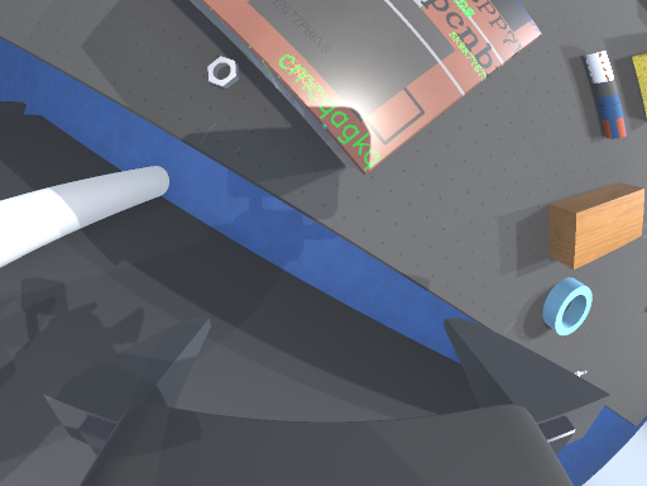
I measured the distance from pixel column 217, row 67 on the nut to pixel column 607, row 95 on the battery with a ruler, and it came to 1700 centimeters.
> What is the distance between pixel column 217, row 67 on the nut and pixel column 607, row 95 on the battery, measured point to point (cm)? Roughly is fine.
1700 centimeters can't be right. It looks like about 28 centimeters.
